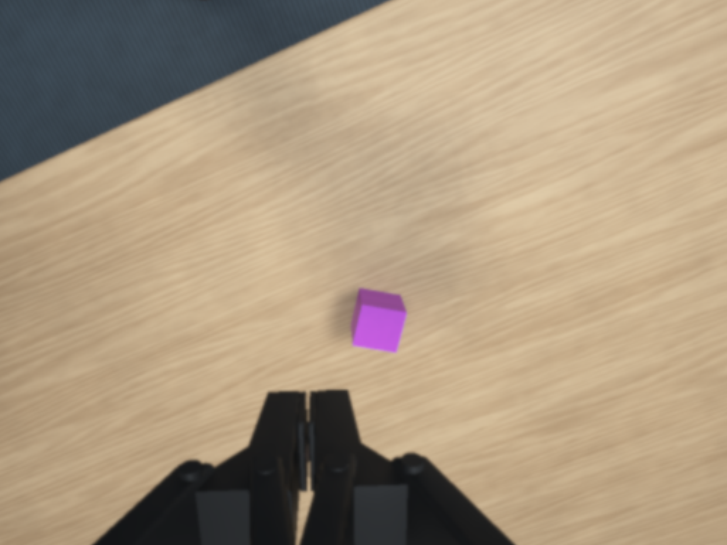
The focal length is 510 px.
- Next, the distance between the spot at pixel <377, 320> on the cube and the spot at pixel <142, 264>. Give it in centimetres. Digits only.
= 20.1
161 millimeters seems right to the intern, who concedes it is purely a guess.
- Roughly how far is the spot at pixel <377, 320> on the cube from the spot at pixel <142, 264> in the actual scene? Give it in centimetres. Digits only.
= 20.1
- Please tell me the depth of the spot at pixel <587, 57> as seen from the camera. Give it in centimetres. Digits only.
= 38.6
